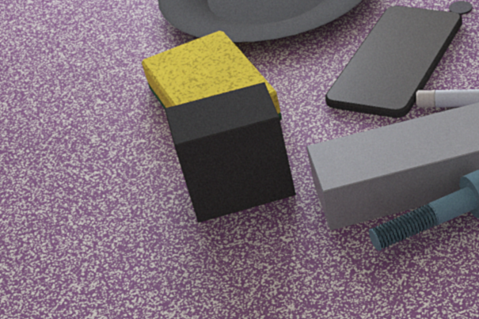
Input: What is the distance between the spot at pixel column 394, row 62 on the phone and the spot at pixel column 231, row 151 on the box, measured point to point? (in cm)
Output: The distance is about 19.4 cm.
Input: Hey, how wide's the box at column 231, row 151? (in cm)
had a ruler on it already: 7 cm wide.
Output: It's 7 cm, as stated.
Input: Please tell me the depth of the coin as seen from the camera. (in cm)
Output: The depth is 89.9 cm.
